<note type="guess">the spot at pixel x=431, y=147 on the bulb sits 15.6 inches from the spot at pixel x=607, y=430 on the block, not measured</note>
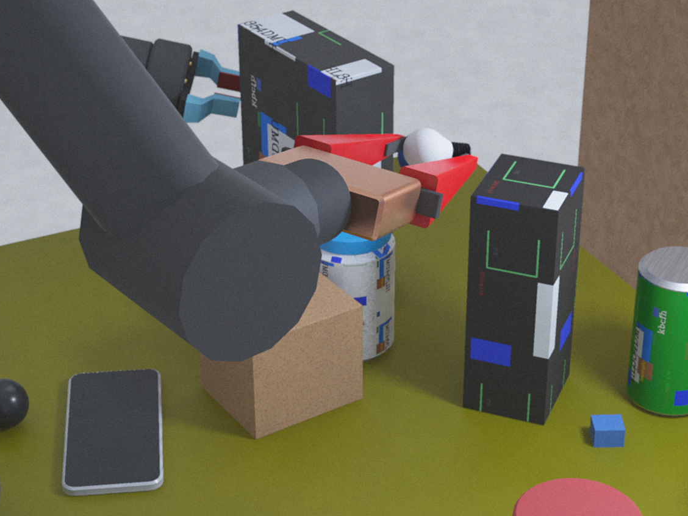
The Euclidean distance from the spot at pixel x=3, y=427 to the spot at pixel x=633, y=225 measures 30.3 inches.
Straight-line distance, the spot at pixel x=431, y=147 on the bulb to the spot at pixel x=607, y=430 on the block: 12.3 inches.
